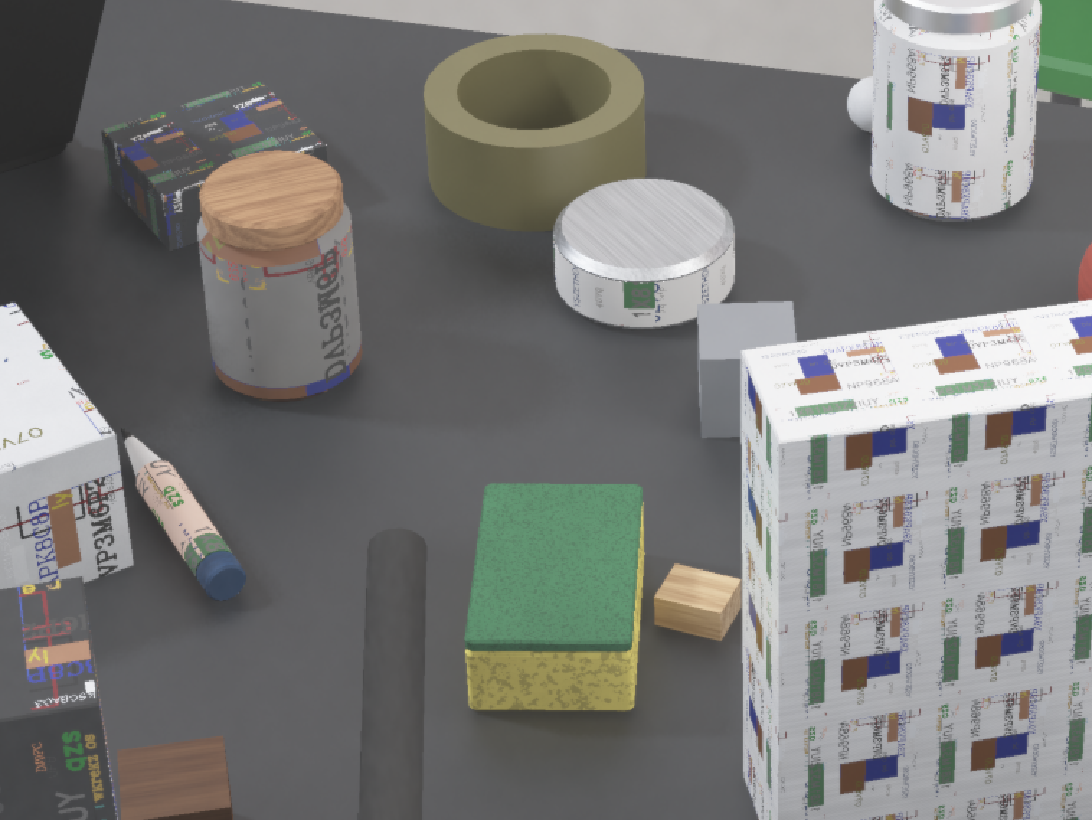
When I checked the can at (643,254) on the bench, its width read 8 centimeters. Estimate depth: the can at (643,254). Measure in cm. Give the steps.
True size: about 8.0 cm, as given
Edge pixels: (555, 255), (734, 255)
Apparent size = 734 - 555 = 179 px
Focal length: about 3340 px
Depth = focal length * true size / apparent size = 3340 * 8.0 / 179 = 149.3 cm
